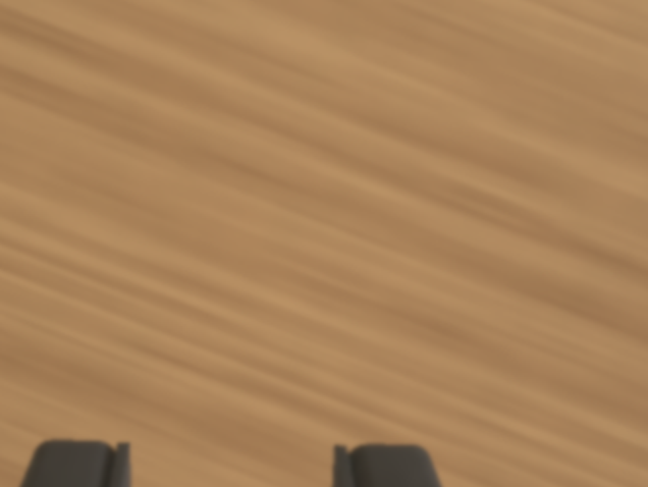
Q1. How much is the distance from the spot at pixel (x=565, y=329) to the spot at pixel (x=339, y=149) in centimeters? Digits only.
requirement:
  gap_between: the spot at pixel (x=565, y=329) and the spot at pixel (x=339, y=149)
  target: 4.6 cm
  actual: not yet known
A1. 3.7

